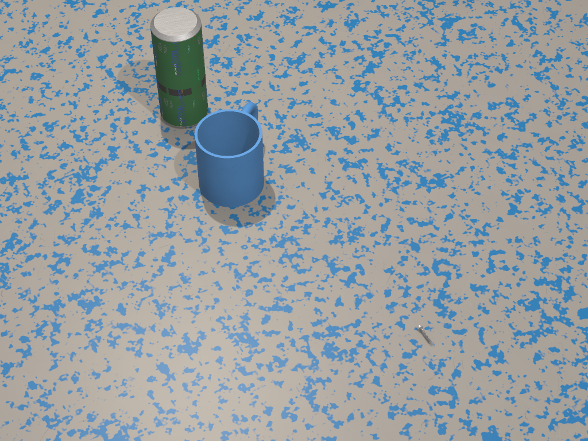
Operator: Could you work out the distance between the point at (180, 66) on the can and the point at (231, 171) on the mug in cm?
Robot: 13 cm.
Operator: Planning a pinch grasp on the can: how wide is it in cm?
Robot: 5 cm.
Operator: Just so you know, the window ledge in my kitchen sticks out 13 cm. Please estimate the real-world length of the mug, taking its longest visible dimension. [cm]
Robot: 10 cm.
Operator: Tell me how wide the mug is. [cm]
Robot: 7 cm.
